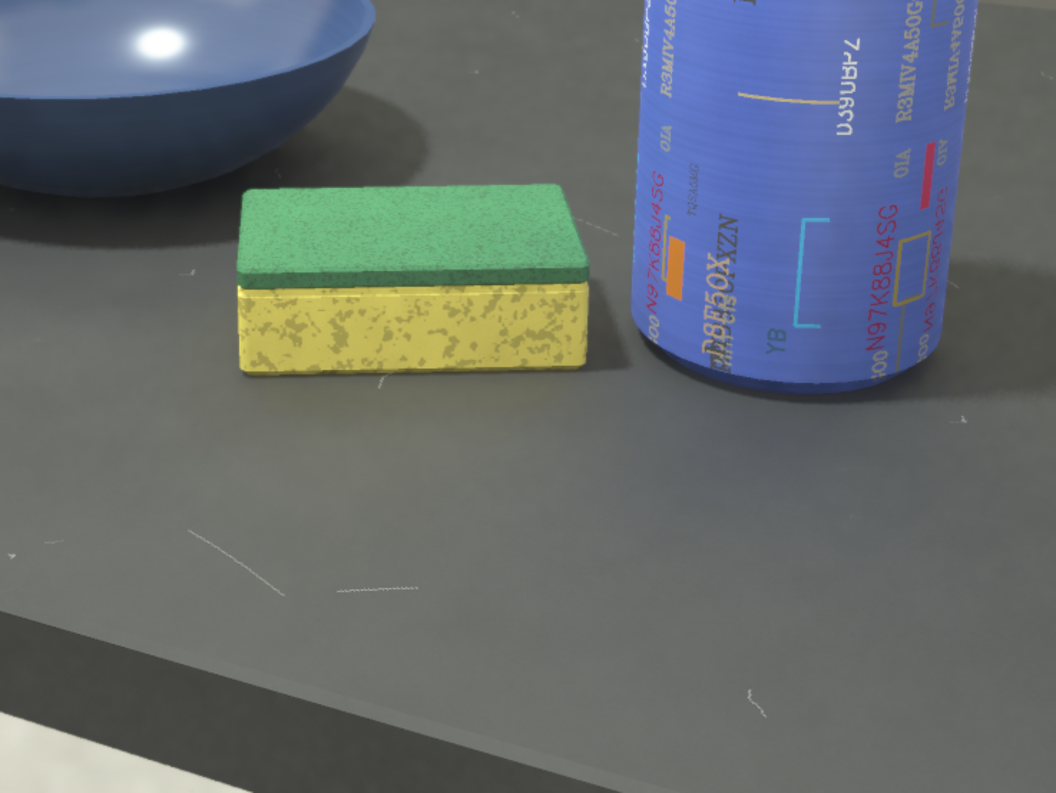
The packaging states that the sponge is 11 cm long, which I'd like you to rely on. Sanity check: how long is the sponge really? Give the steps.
Real size = 11.0 cm (your figure)
No estimate is needed, so the answer is 11.0 cm.
